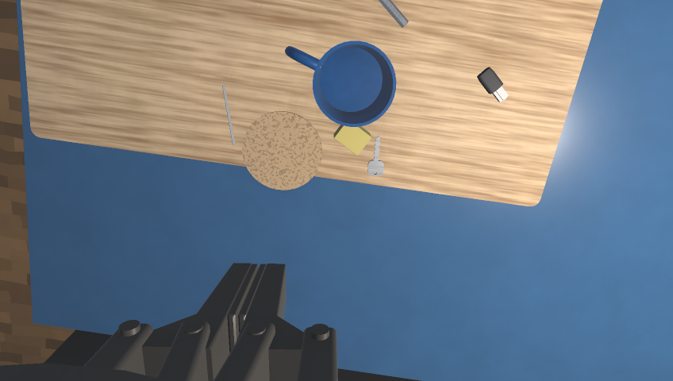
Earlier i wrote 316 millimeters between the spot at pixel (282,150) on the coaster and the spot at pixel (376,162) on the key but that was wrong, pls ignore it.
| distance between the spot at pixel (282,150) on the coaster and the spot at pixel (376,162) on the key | 116 millimeters |
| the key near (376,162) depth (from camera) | 507 millimeters |
